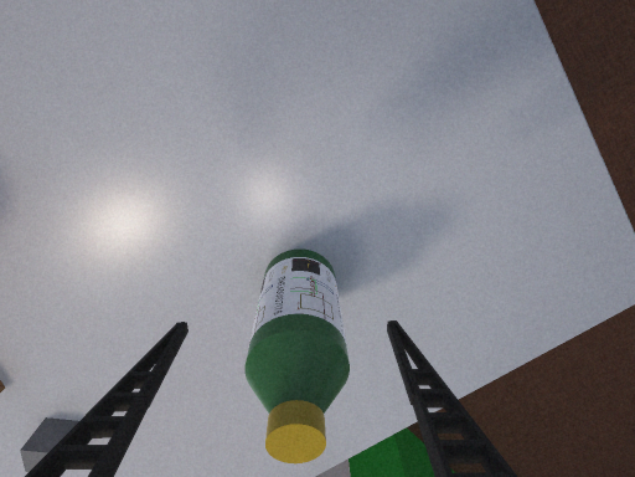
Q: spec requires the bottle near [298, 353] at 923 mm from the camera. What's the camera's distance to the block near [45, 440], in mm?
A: 339 mm from the camera.
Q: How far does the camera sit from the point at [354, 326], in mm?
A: 322 mm from the camera.
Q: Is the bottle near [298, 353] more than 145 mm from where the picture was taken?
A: Yep
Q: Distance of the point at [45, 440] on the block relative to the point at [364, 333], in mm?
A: The distance is about 346 mm.
